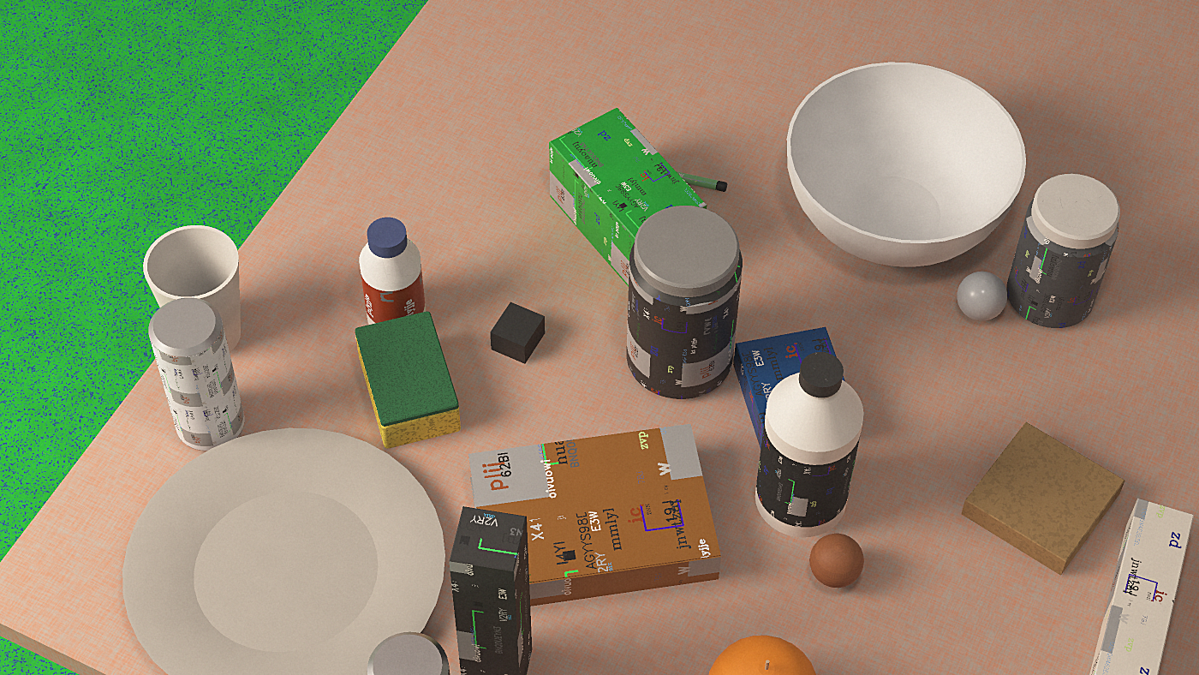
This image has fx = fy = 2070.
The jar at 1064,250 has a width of 7cm.
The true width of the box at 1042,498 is 9cm.
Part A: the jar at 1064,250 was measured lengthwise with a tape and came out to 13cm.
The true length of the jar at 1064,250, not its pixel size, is 13cm.
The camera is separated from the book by 155cm.
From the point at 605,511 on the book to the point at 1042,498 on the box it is 33cm.
